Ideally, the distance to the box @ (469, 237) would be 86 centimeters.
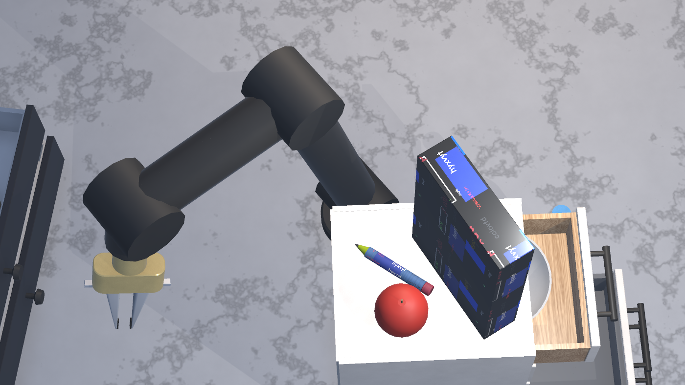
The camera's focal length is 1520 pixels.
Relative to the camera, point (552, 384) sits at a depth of 246 centimeters.
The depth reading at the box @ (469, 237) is 190 centimeters.
